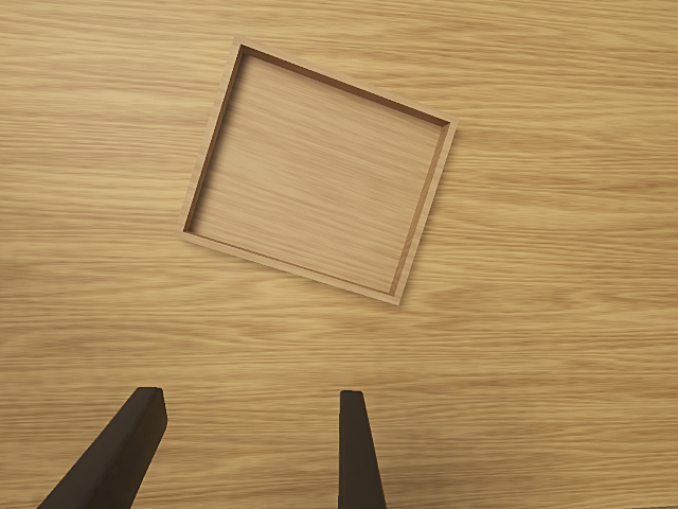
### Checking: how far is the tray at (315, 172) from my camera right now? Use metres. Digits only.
0.302

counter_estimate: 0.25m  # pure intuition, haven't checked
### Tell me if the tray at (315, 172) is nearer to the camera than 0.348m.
Yes

